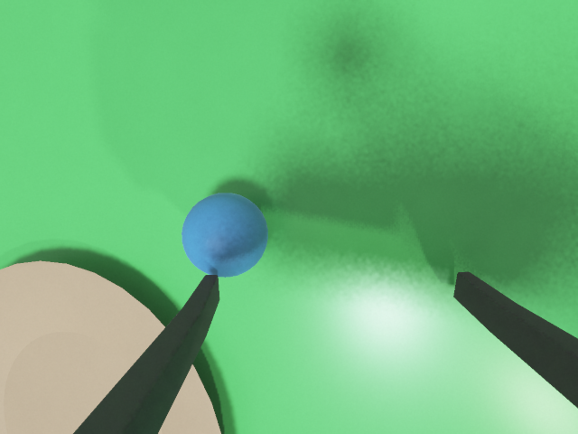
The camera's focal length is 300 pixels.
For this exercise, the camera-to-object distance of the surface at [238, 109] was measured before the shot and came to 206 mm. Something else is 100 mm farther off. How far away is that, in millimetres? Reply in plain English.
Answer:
That would be 306 mm.
